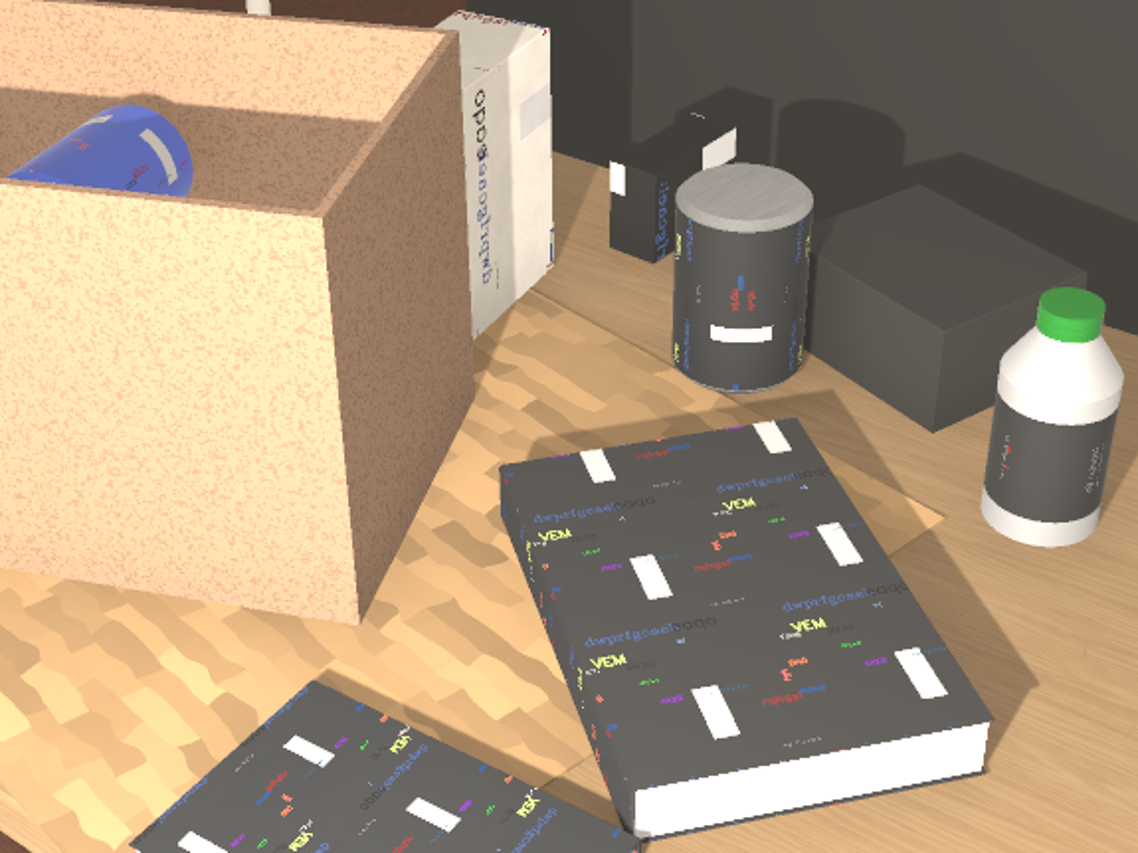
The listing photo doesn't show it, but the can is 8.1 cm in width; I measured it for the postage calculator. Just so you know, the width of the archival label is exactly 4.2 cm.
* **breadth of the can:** 8.1 cm
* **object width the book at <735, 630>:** 18.4 cm
